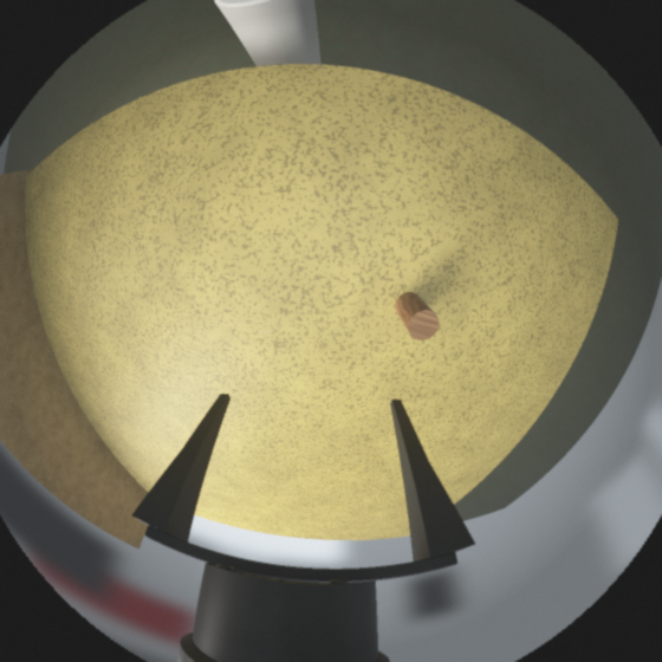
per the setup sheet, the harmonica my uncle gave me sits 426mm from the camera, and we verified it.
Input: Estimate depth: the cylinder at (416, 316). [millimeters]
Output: 150mm
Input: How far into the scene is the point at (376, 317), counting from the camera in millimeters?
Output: 193mm
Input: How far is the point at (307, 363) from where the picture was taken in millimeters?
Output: 216mm
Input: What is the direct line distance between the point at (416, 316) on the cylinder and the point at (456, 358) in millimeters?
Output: 101mm
